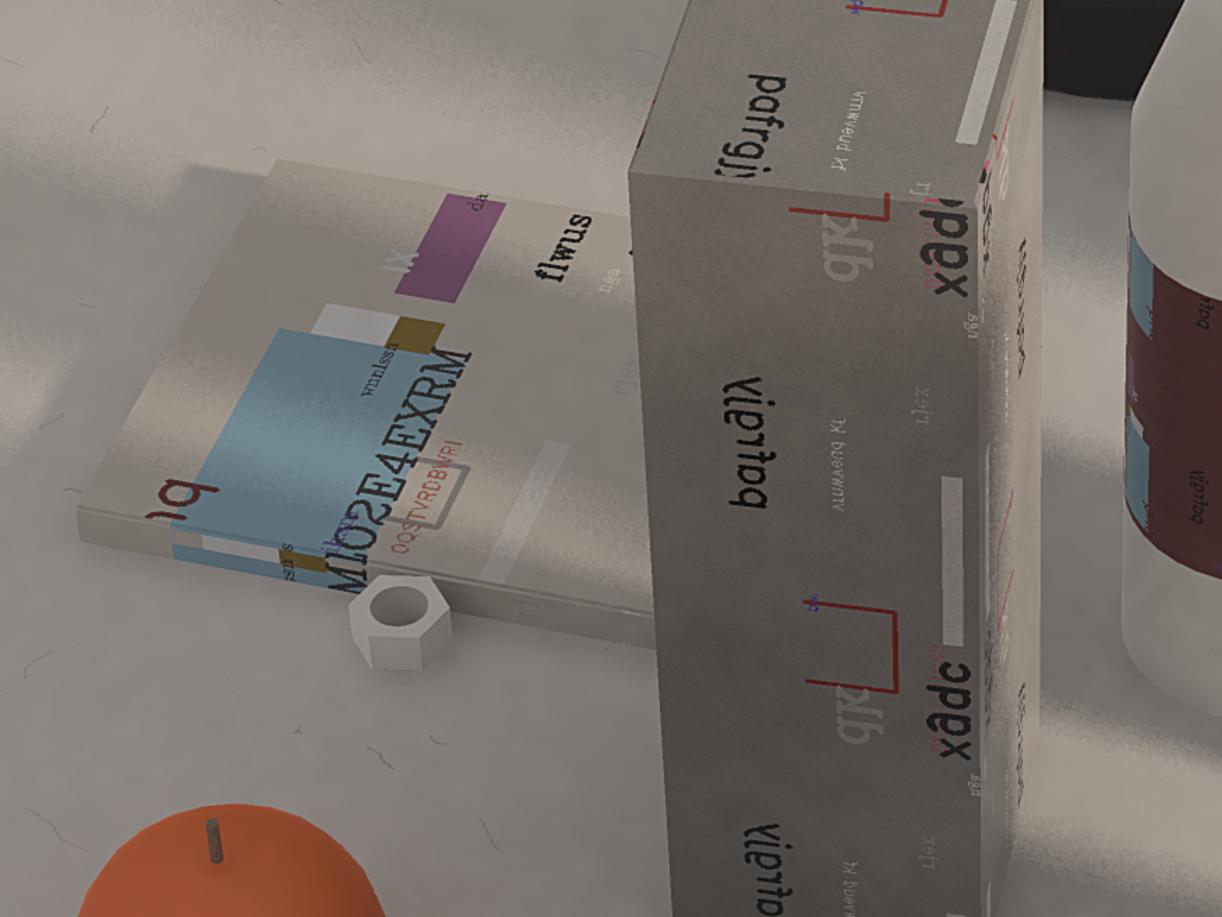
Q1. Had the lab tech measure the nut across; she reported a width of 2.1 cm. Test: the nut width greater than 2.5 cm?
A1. No.

